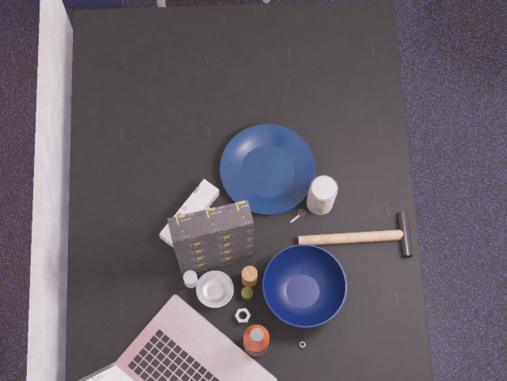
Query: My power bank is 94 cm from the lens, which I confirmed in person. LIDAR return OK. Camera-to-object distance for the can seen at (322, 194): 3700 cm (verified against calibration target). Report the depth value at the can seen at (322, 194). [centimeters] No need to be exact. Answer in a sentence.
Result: Roughly 204 cm. The 3700 cm figure must have the wrong number or unit.
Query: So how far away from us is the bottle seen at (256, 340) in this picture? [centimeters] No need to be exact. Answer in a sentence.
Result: The bottle seen at (256, 340) sits about 192 cm away.
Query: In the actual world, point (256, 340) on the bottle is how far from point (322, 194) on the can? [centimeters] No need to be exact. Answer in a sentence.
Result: It's about 38 cm.
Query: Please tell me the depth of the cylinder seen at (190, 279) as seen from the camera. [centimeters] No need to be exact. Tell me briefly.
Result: Roughly 205 cm from the viewpoint.
